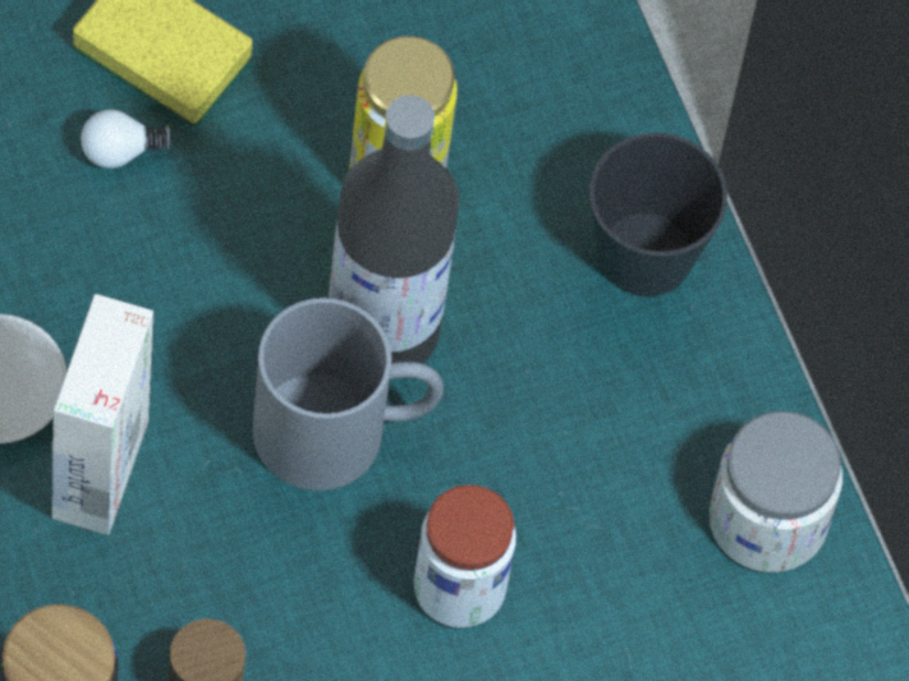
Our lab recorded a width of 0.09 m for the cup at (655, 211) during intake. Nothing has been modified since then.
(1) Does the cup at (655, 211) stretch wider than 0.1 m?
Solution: no
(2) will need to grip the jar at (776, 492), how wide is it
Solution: 0.08 m wide.
